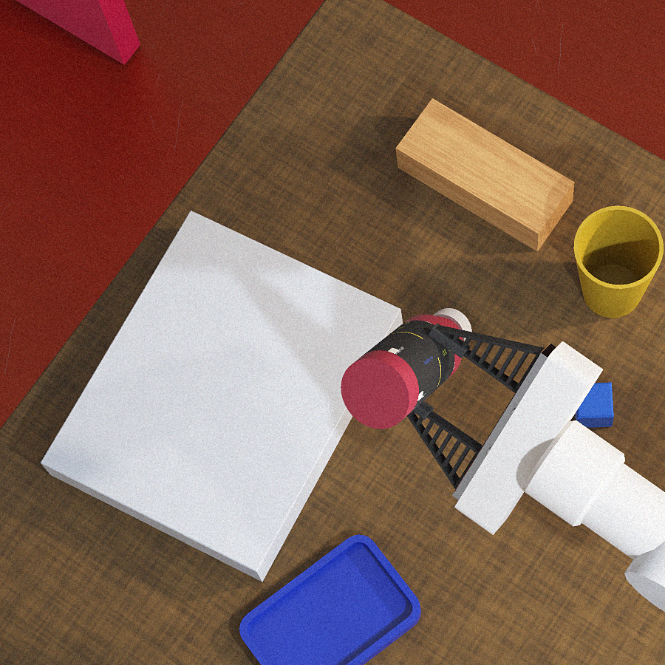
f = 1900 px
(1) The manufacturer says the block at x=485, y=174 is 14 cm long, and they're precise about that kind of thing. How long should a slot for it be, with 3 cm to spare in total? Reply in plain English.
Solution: That would be 17 cm.
